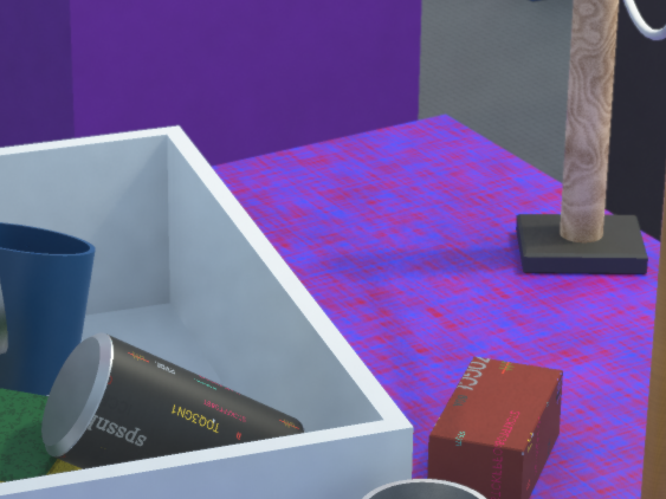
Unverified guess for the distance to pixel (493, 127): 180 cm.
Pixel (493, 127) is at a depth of 373.5 cm.
